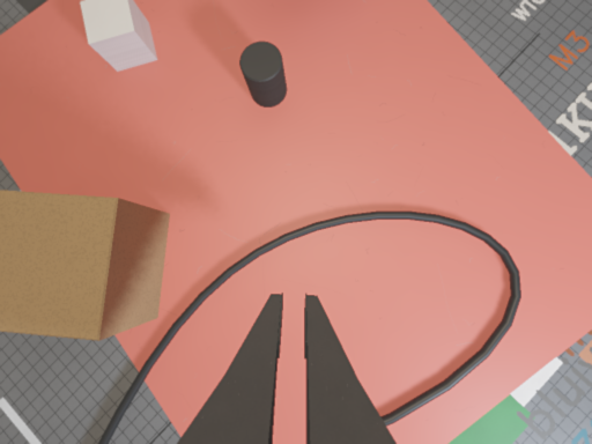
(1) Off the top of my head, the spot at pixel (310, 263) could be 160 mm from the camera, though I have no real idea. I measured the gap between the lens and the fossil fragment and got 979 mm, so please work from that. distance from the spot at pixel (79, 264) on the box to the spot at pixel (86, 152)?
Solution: 107 mm
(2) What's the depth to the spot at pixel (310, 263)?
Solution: 209 mm
